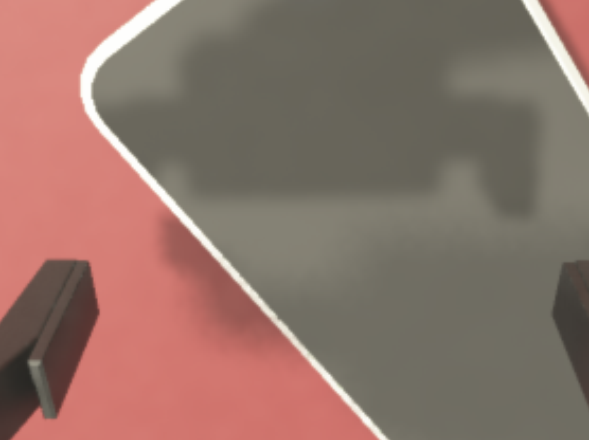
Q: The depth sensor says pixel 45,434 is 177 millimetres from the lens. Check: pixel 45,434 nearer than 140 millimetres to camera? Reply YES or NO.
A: NO
